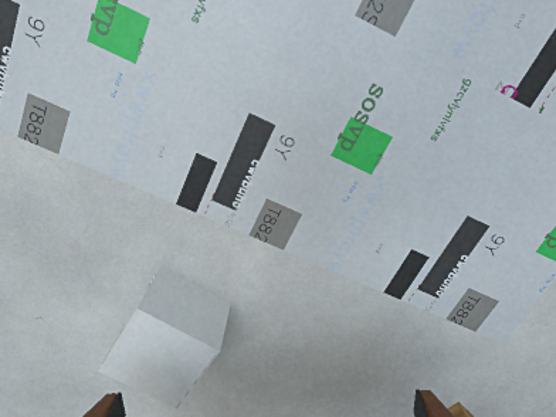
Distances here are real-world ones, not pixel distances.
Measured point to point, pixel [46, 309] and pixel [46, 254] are 32 millimetres apart.
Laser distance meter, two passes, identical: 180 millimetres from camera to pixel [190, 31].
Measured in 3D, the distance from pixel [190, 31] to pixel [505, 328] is 199 millimetres.
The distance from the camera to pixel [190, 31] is 180 millimetres.
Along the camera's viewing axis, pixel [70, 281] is 223 millimetres out.
